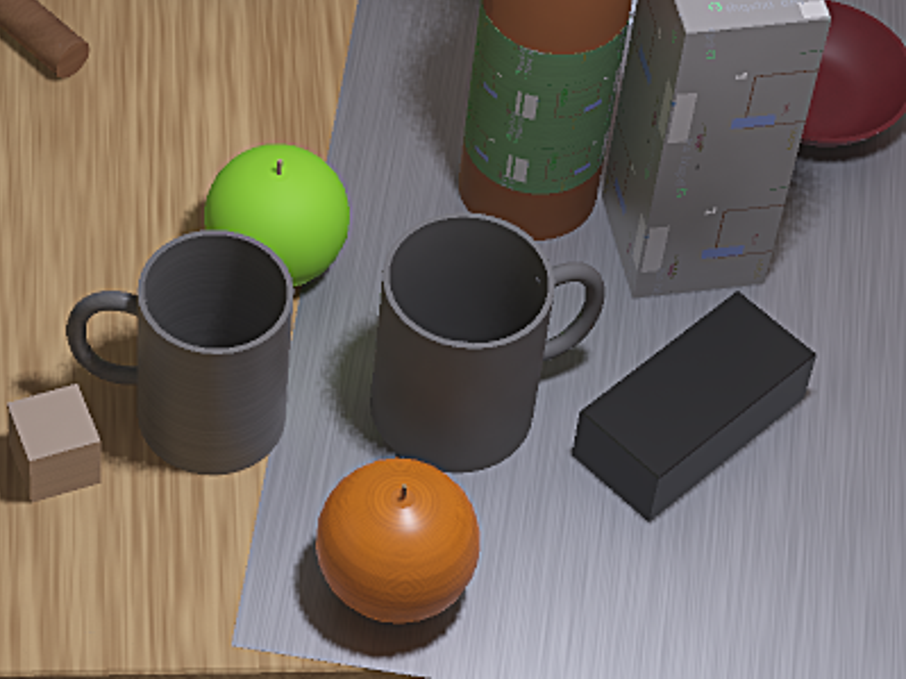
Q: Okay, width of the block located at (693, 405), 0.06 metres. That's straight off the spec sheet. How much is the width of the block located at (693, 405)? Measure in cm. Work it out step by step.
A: True span = 6.0 cm (your figure)
Answer: 6.0 cm
